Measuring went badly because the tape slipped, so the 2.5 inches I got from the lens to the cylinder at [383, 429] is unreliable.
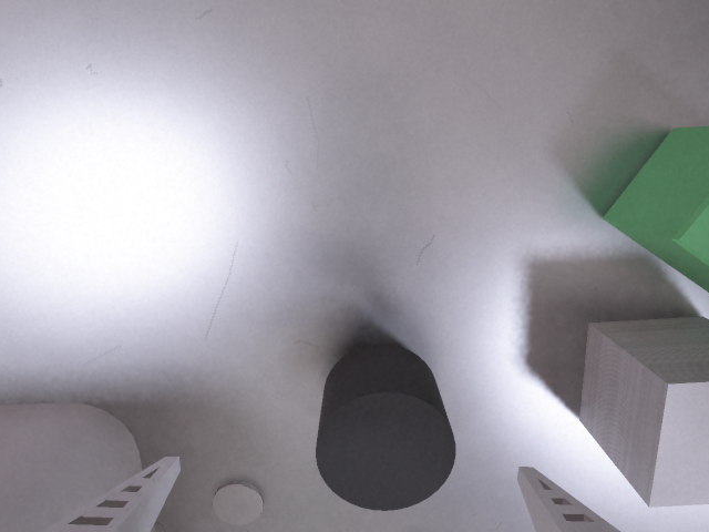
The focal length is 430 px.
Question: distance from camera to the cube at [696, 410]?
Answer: 4.6 inches

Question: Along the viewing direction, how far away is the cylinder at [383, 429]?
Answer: 5.1 inches

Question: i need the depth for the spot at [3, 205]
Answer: 5.7 inches

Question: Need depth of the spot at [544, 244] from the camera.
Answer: 5.8 inches

